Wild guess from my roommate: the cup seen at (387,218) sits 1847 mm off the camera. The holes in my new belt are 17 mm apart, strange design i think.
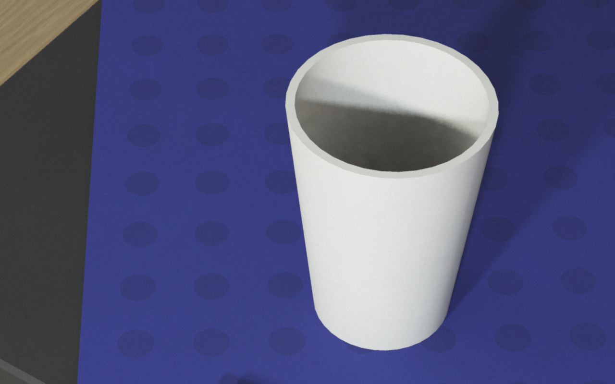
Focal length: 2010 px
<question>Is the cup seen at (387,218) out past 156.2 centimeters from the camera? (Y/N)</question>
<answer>N</answer>
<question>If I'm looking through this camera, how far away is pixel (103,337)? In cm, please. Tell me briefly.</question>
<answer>Somewhere near 71.1 centimeters.</answer>
